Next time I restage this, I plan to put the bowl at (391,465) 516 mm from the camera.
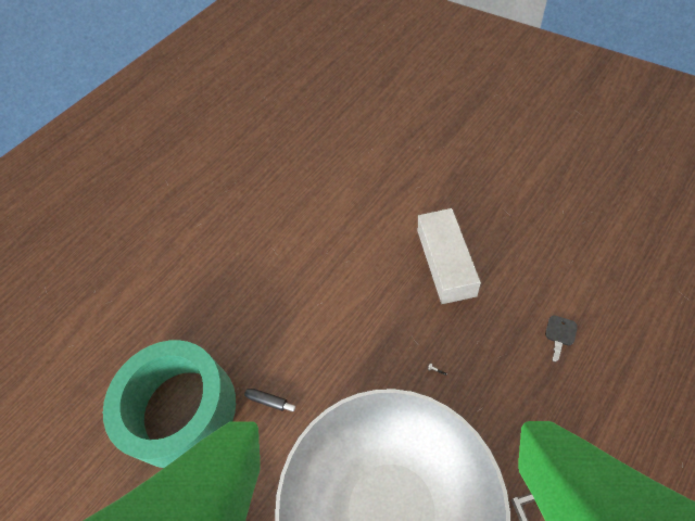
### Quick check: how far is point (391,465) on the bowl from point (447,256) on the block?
208 mm

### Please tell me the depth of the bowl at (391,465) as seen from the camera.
430 mm

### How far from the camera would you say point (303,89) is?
715 mm

